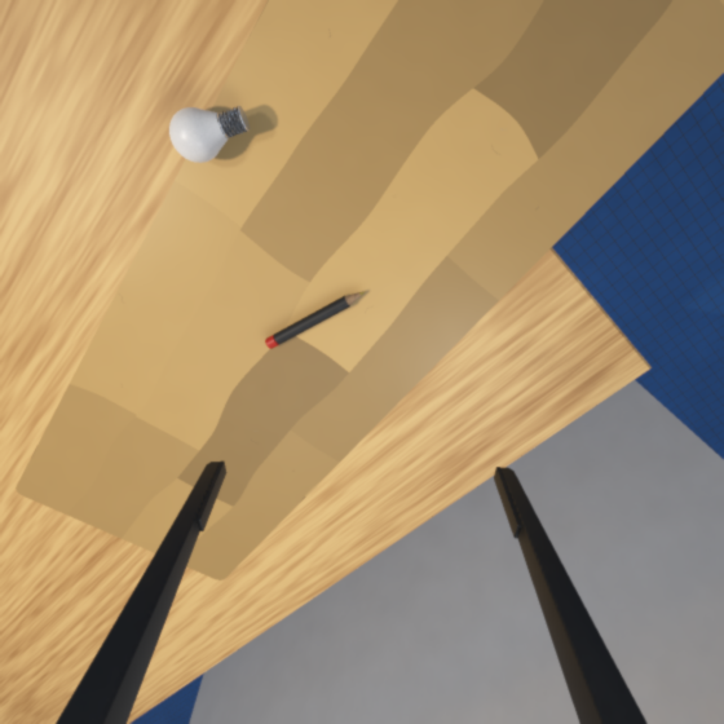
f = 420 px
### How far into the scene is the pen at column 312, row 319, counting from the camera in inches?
roughly 12 inches

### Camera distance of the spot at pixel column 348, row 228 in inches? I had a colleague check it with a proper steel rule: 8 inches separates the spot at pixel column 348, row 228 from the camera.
8 inches

